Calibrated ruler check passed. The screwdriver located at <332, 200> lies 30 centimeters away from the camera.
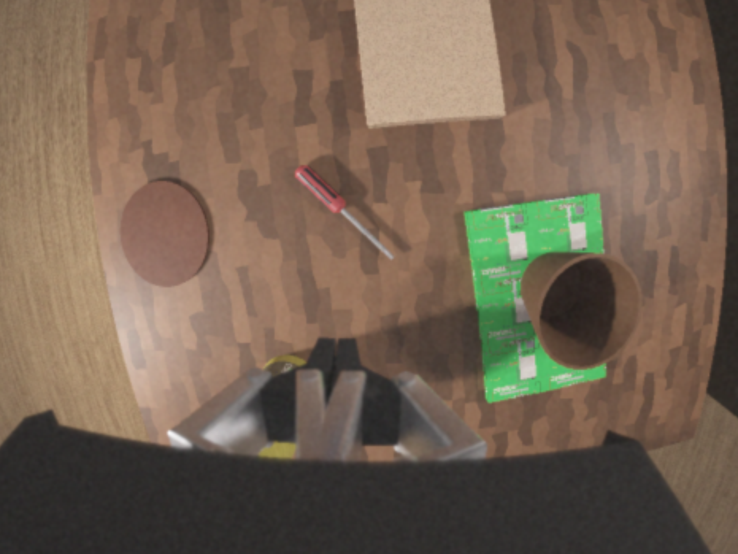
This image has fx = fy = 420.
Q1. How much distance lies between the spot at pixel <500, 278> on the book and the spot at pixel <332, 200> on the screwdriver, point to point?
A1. 13.8 centimeters

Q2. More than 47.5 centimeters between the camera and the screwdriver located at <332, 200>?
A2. no

